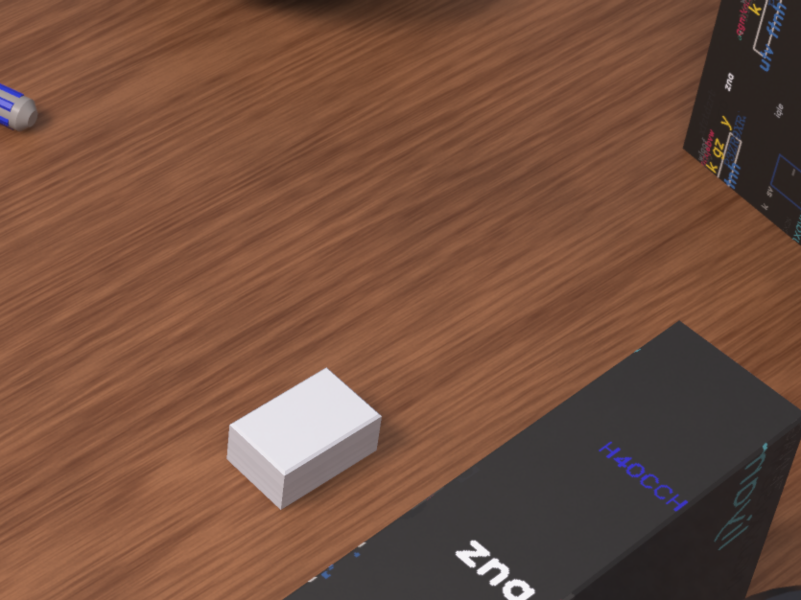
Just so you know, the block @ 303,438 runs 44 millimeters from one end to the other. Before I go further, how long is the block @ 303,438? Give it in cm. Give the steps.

Physical size ≈ 4.4 cm (as stated)
There's nothing to calculate: the length is 4.4 cm.
